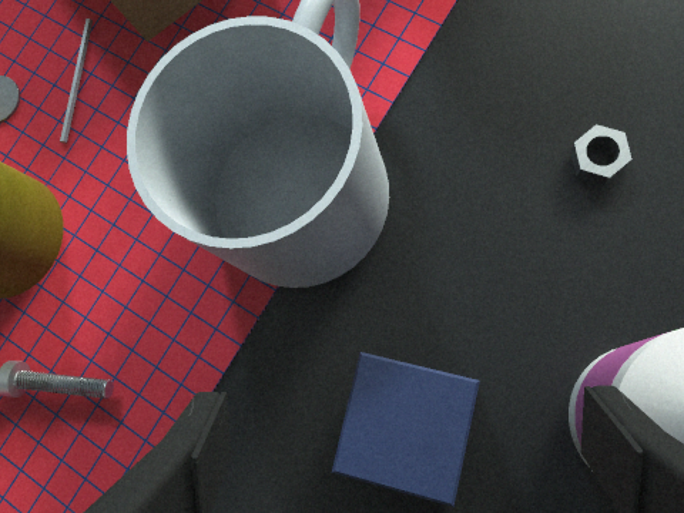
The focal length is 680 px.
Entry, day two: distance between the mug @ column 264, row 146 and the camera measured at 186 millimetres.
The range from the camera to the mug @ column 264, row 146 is 186 millimetres.
